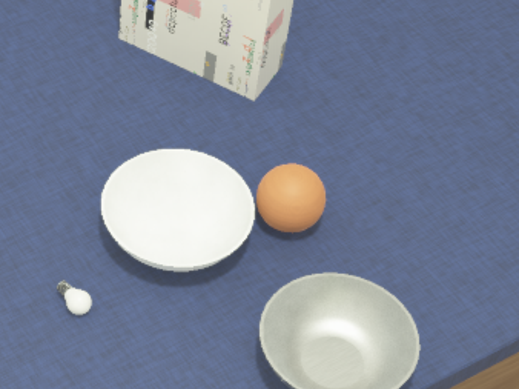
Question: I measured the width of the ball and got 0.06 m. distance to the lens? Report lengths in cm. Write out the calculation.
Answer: Actual size ≈ 6.0 cm, as given
Edge pixels: (257, 198), (324, 198)
Apparent size = 324 - 257 = 67 px
Focal length ≈ 1600 px
Distance = focal length × actual size / apparent size = 1600 × 6.0 / 67 = 143.3 cm
